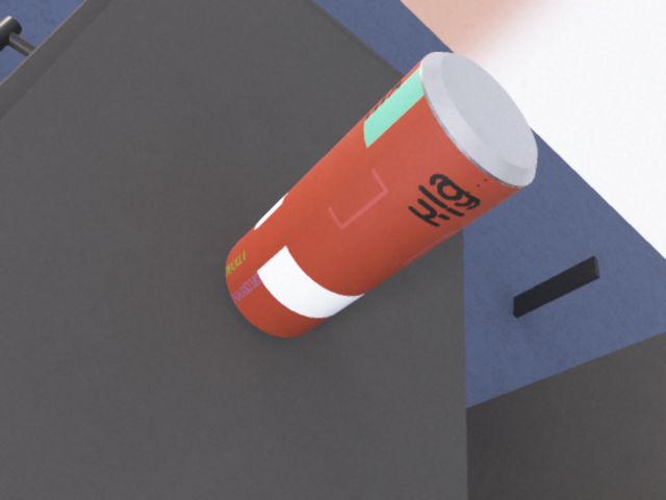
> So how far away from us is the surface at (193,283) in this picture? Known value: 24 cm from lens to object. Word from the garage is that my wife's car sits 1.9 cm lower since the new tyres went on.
You said it's 24 cm.
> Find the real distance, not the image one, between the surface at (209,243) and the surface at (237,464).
Straight line: 9.7 cm.
